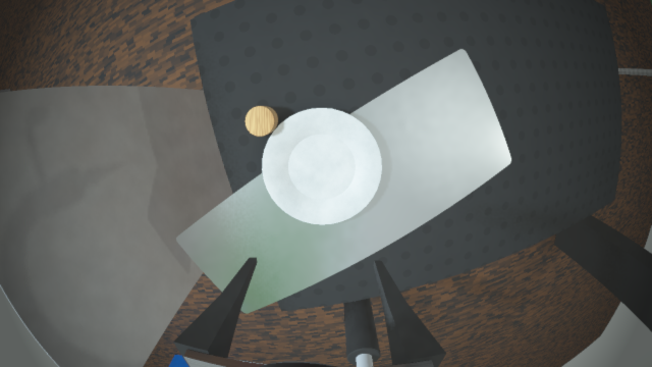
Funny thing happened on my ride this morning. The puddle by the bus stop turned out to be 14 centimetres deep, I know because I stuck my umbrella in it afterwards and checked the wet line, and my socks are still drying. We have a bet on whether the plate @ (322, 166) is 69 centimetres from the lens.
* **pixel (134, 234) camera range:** 50 centimetres
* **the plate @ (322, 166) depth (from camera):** 41 centimetres
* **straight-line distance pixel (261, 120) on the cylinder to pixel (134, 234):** 47 centimetres
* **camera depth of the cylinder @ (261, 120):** 37 centimetres
